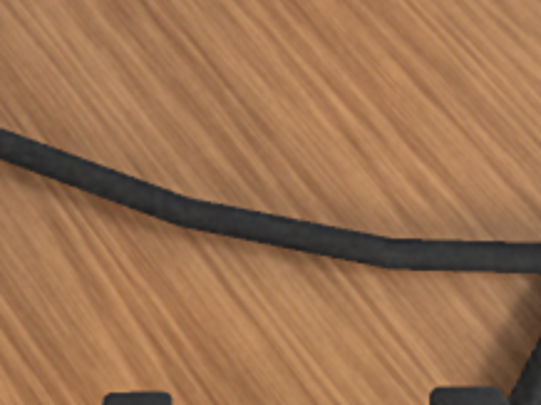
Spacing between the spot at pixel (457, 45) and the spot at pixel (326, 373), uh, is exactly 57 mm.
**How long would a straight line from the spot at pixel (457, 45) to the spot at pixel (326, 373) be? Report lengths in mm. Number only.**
57

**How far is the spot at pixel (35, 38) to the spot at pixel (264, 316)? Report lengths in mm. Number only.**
57

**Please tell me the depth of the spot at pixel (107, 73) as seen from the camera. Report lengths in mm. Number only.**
129

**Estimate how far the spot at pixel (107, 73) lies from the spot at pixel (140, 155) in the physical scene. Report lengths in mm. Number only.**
15

